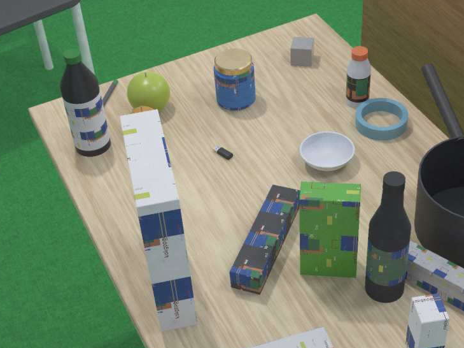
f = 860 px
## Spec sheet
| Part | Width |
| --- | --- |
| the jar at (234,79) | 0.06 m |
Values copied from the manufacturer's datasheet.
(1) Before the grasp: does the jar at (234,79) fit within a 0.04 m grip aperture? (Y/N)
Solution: N.
